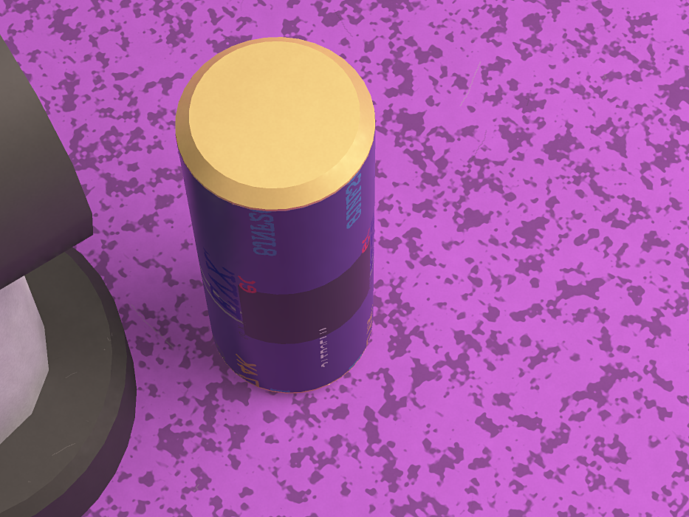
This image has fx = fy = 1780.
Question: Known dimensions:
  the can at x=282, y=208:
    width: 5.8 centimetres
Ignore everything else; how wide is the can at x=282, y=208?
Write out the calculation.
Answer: True span ≈ 5.8 cm, as given
There's nothing to calculate: the width is 5.8 cm.
